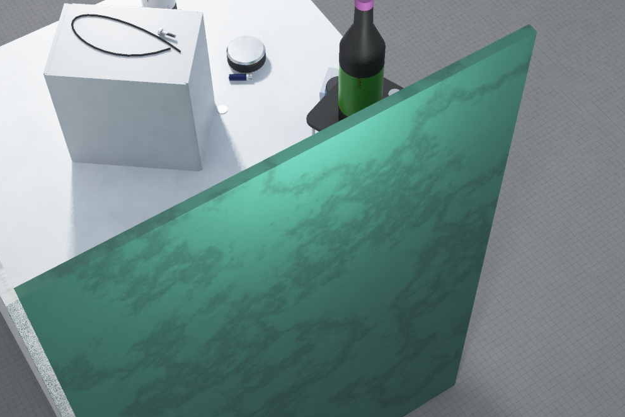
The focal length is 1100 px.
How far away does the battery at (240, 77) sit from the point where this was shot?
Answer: 2.36 meters
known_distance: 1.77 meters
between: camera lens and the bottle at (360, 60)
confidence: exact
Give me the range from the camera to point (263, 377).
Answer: 2.17 meters
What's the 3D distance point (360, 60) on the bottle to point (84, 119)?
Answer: 0.64 meters
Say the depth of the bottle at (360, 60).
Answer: 1.77 meters
